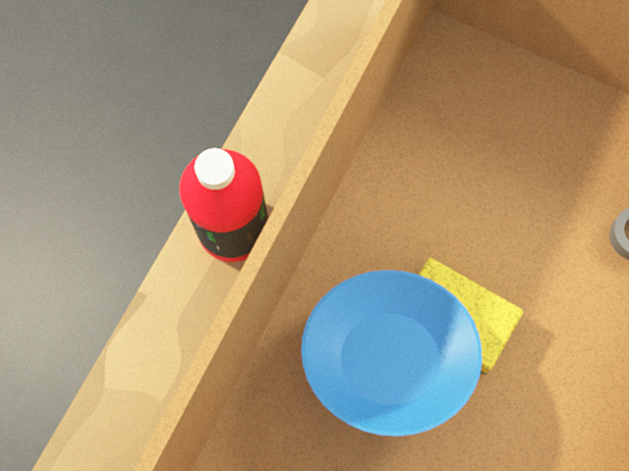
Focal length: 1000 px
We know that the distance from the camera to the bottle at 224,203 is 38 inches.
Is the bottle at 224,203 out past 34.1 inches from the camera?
Yes
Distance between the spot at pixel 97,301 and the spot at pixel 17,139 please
16.2 inches
